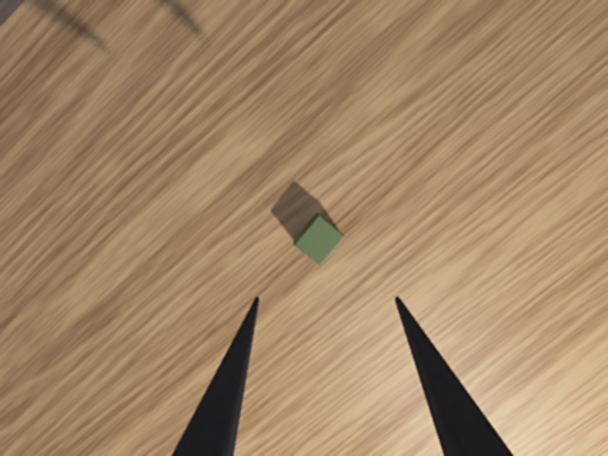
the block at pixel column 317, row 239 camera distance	21.8 cm
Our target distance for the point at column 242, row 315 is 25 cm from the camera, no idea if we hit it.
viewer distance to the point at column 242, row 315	25.1 cm
